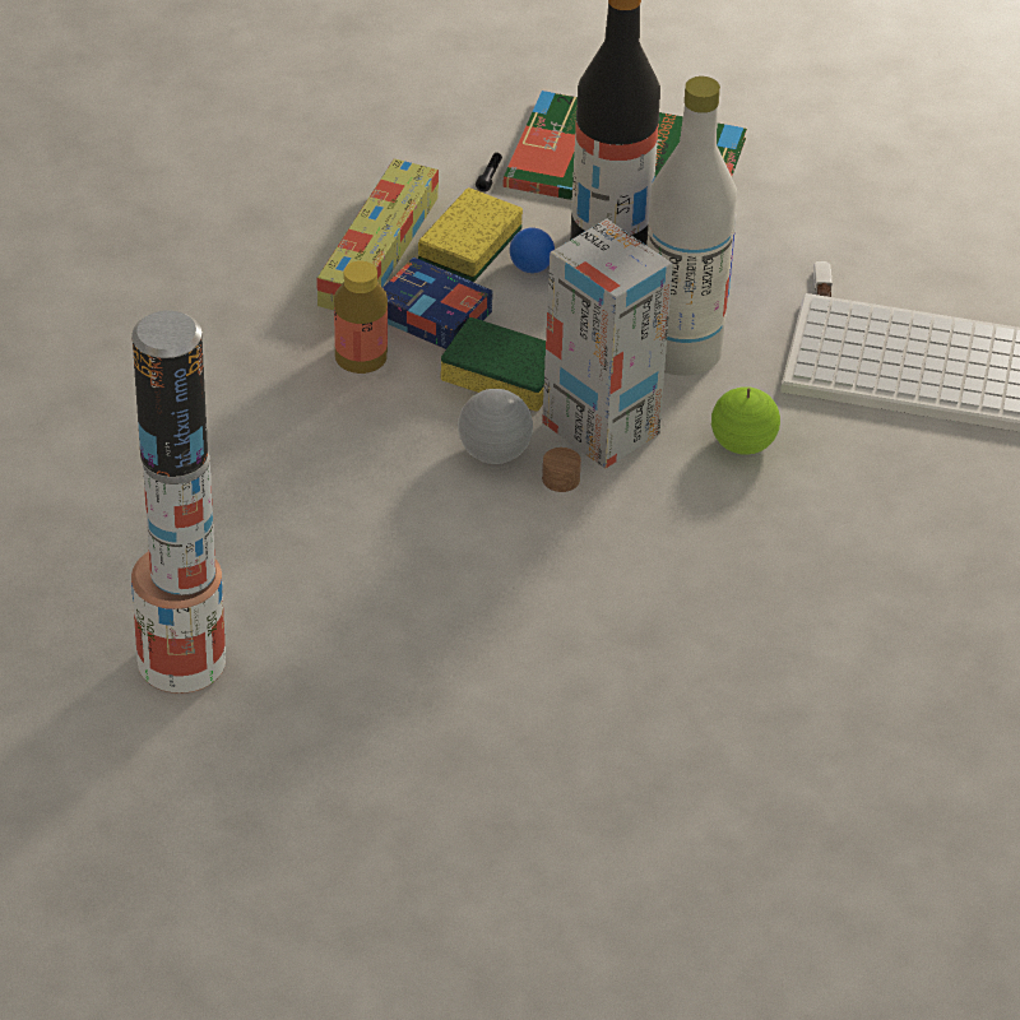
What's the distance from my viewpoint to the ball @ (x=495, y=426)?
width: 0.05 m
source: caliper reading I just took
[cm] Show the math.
Physical size = 5.0 cm, as given
Edge pixels: (458, 426), (532, 426)
Size in the image = 532 − 458 = 74 px
Focal length ≈ 3370 px
Depth = focal length × physical size ÷ size in the image = 3370 × 5.0 ÷ 74 = 227.7 cm
